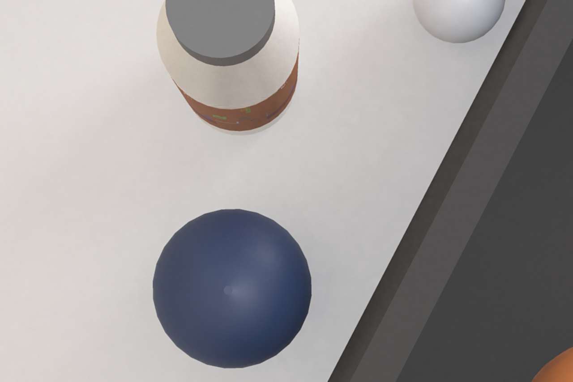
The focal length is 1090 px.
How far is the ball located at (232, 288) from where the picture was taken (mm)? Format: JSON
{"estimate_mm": 360}
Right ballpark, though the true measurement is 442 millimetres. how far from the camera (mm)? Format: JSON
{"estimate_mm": 442}
